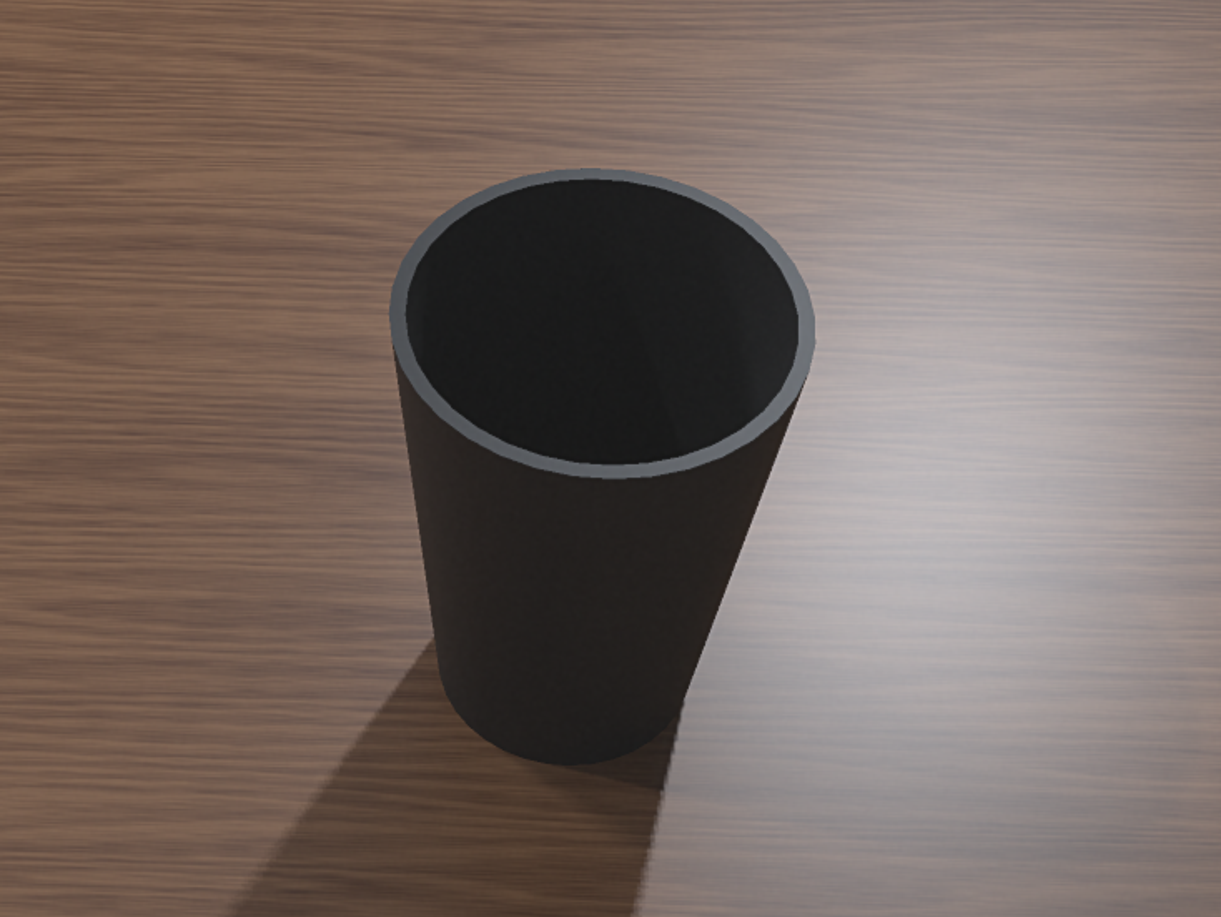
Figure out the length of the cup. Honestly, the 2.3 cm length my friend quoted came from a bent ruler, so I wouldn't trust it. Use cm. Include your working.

Distance from the camera ≈ 50.3 cm
Endpoints: (455, 709), (658, 177)
Size in the image = √((658 - 455)² + (709 - 177)²) = 569 px
Focal length ≈ 2530 px
True size = distance from the camera × size in the image / focal length = 50.3 × 569 / 2530 = 11.3 cm
